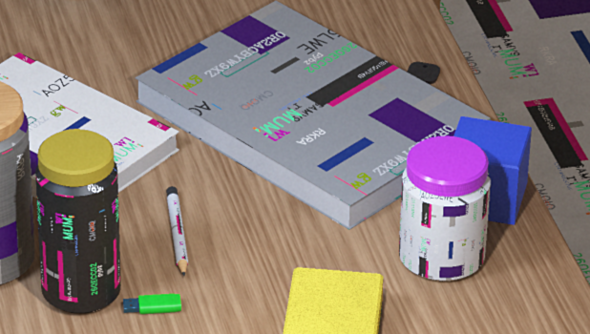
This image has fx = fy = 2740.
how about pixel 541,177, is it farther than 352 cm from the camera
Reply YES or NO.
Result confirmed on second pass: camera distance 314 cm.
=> NO
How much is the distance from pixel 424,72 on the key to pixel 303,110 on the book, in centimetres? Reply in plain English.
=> 12 cm
